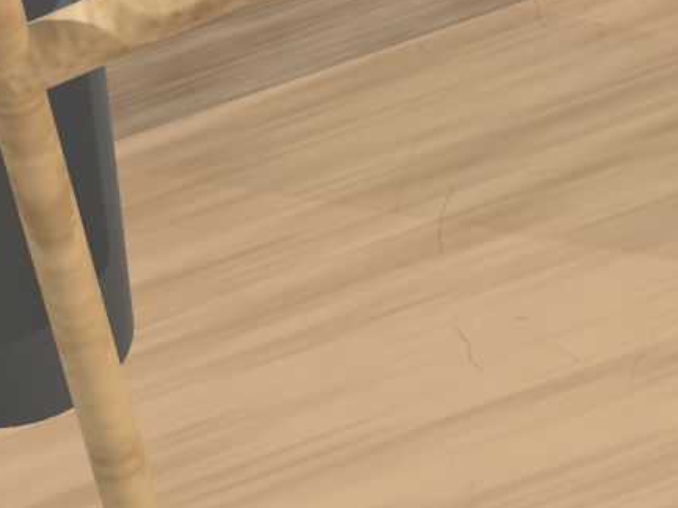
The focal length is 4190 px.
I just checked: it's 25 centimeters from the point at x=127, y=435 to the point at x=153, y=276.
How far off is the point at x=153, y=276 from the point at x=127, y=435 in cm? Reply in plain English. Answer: Between the point at x=127, y=435 and the point at x=153, y=276, the distance is 25 centimeters.
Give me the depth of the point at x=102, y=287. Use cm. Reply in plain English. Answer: The camera sees the point at x=102, y=287 at a depth of 68.9 centimeters.
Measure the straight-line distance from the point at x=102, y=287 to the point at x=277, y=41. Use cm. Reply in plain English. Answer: The Euclidean distance from the point at x=102, y=287 to the point at x=277, y=41 measures 109.8 centimeters.
